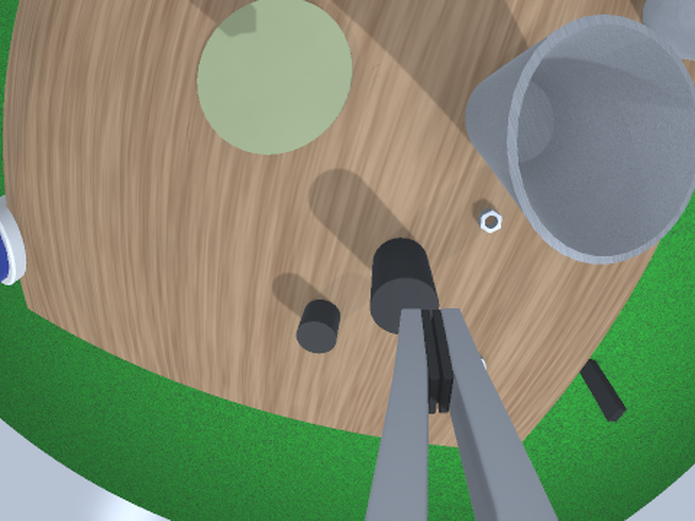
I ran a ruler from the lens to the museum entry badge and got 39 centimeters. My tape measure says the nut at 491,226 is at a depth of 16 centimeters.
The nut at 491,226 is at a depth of 16 centimeters.
